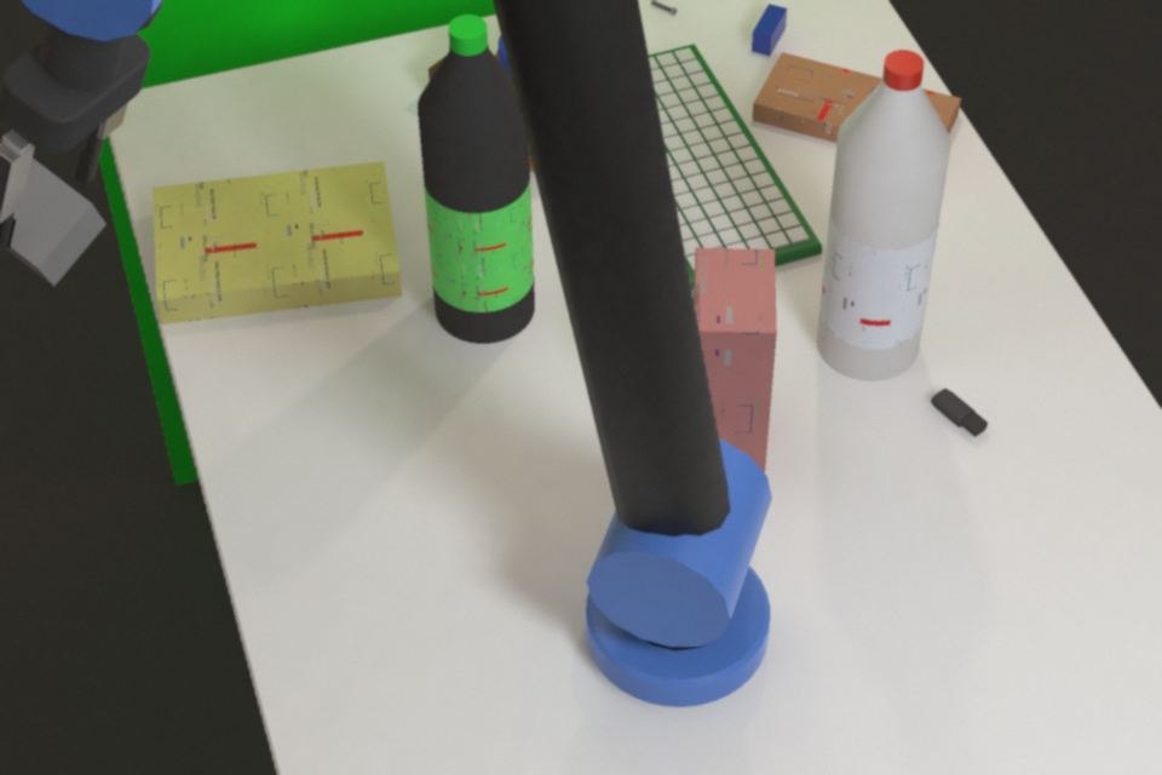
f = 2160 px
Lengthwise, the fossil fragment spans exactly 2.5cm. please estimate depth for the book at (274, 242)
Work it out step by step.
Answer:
Actual size ≈ 20.9 cm
Edges: (155, 256), (392, 228)
Size in pixels = √((392 - 155)² + (256 - 228)²) = 239 px
Distance = focal length · actual size / size in pixels = 2160 · 20.9 / 239 = 188.9 cm
